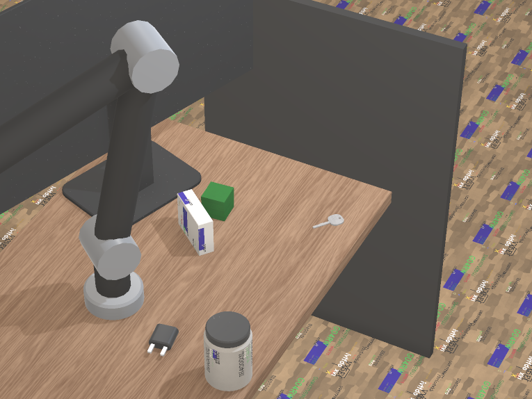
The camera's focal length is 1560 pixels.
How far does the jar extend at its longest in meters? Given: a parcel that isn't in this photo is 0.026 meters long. About 0.13 meters.
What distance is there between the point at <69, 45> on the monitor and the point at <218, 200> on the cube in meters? About 0.4 meters.
